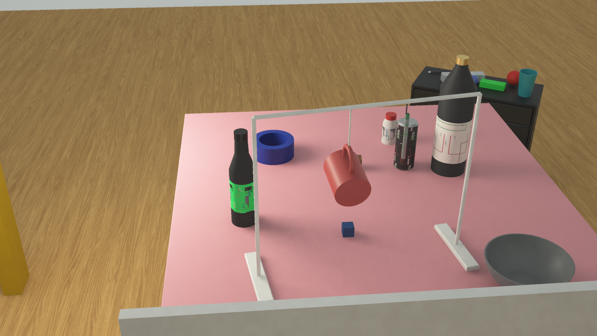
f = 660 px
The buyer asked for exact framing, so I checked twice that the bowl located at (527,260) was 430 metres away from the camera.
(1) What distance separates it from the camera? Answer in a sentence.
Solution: About 1.38 metres, going by the photo. Is 430 metres a typo?
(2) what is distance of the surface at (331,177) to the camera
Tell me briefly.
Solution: Depth: 1.25 metres.
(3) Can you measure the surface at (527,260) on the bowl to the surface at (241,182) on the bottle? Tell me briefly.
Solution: roughly 0.63 metres
